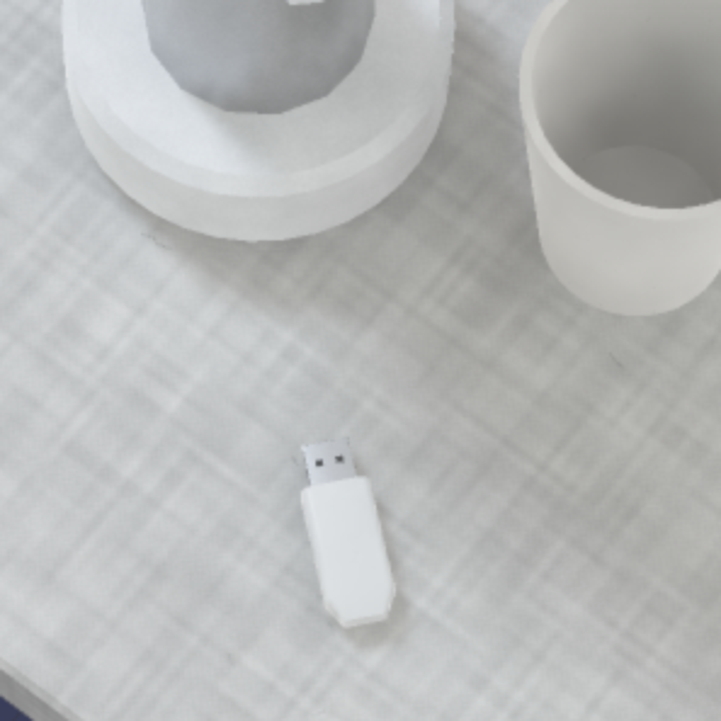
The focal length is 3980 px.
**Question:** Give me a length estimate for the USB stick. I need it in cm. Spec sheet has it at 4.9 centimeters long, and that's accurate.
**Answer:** 4.9

